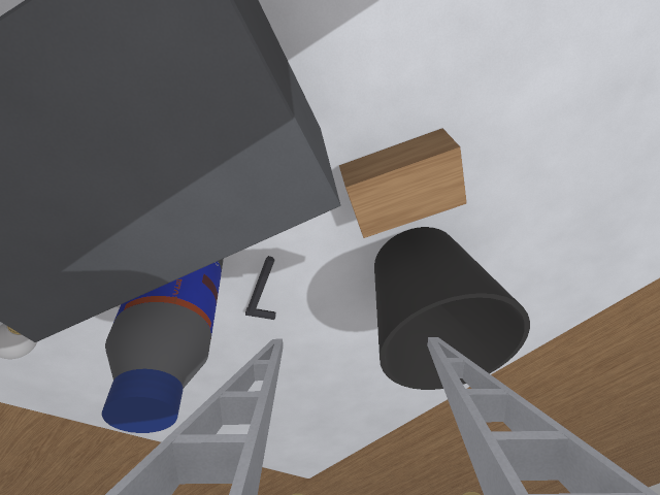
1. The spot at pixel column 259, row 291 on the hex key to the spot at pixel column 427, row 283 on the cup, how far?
The straight-line distance between the spot at pixel column 259, row 291 on the hex key and the spot at pixel column 427, row 283 on the cup is 12 centimetres.
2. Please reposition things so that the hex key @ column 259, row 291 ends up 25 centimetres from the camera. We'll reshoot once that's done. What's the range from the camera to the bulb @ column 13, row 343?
The depth of the bulb @ column 13, row 343 is 24.7 centimetres.
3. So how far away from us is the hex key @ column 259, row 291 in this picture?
The z-distance from the camera to the hex key @ column 259, row 291 is 26.7 centimetres.
